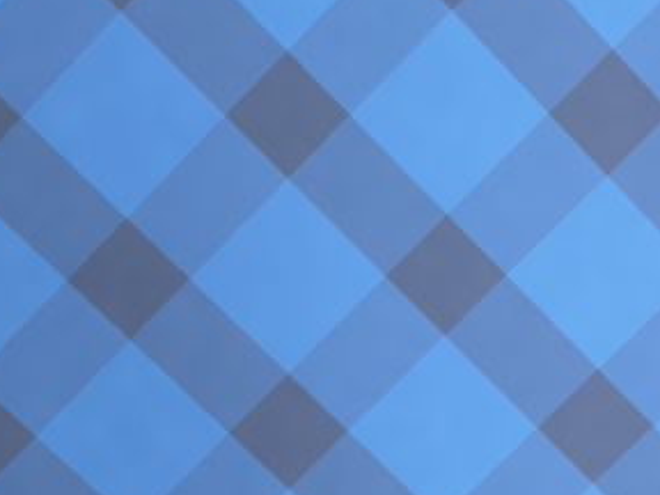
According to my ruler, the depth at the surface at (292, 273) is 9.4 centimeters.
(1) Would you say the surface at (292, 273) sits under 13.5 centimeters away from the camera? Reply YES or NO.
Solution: YES
